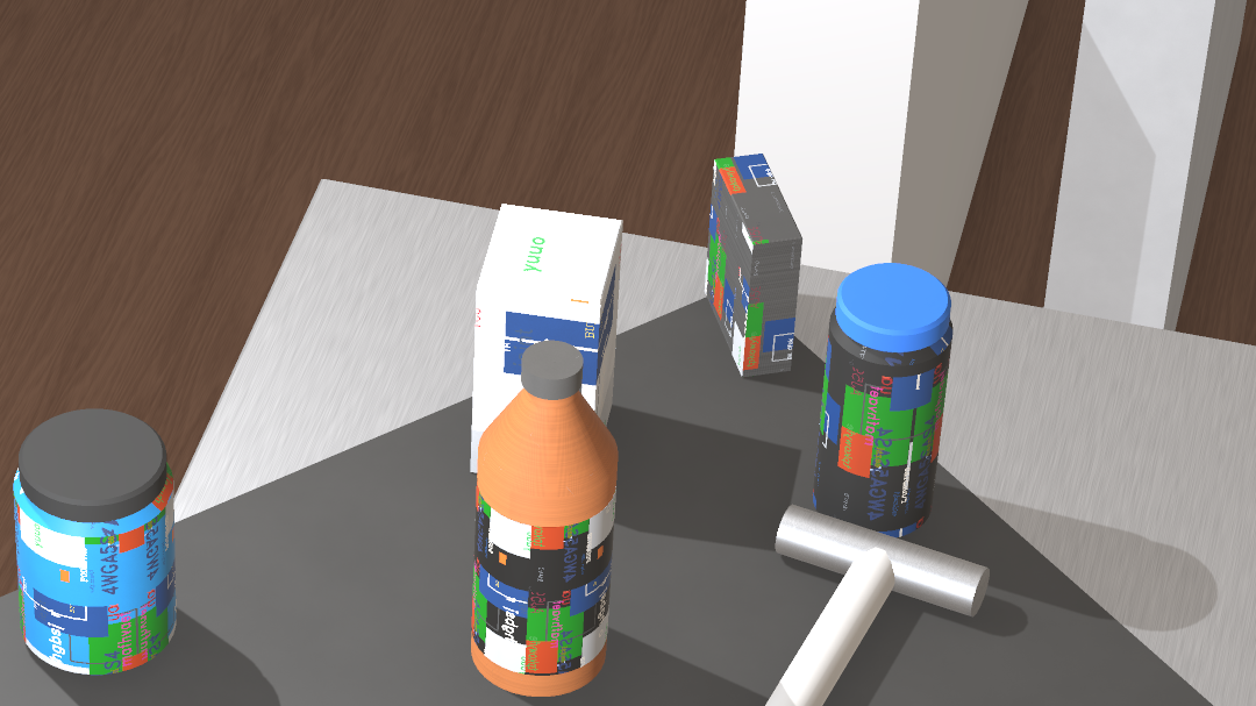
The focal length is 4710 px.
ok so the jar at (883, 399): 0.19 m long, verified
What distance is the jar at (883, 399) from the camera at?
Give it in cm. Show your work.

Actual span = 19.0 cm (as stated)
Edges: (867, 527), (898, 264)
Span in the image = √((898 − 867)² + (527 − 264)²) = 265 px
Distance from the camera = focal length × actual span ÷ span in the image = 4710 × 19.0 ÷ 265 = 337.7 cm
